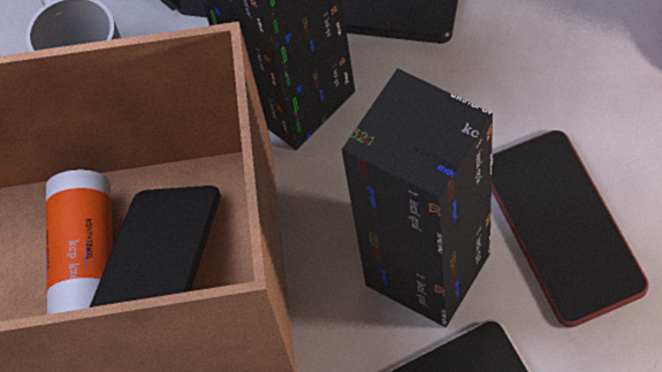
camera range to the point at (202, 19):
115cm
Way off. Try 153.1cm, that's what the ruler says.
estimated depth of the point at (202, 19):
153.1cm
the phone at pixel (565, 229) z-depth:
135.8cm
